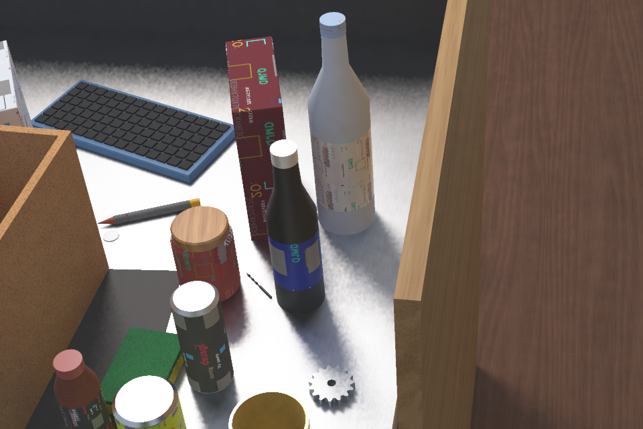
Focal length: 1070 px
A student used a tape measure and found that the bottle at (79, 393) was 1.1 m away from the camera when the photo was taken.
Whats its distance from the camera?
No need to estimate: it's 1.1 m.
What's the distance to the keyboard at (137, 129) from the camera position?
1.568 m.
